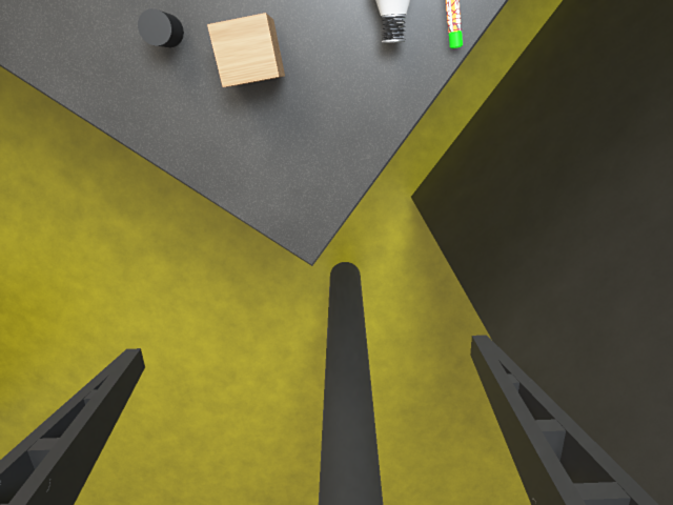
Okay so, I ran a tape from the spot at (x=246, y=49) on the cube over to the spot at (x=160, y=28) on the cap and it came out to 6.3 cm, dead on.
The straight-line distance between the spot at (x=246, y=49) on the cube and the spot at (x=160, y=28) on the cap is 6.3 cm.
